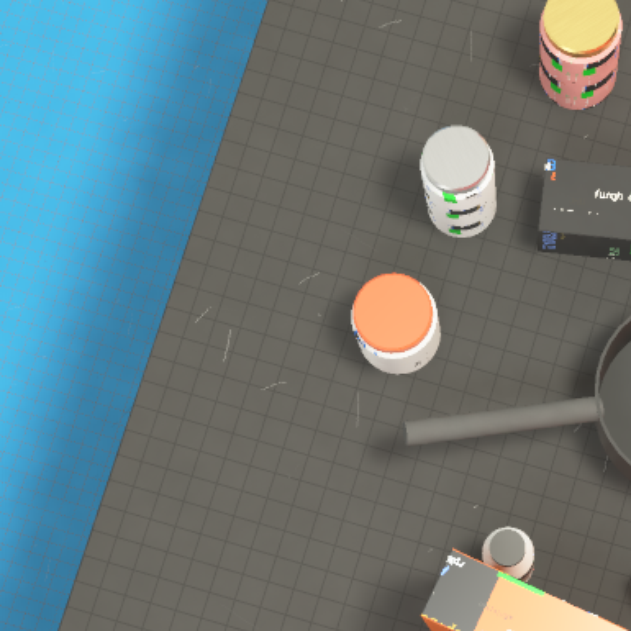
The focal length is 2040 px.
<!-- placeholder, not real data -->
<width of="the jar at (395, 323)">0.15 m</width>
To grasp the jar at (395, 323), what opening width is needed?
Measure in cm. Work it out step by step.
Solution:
Distance ≈ 176.1 cm
Edge pixels: (356, 337), (435, 310)
Size in pixels = √((435 − 356)² + (337 − 310)²) = 83 px
Actual size = distance × size in pixels / focal length = 176.1 × 83 / 2040 = 7.2 cm
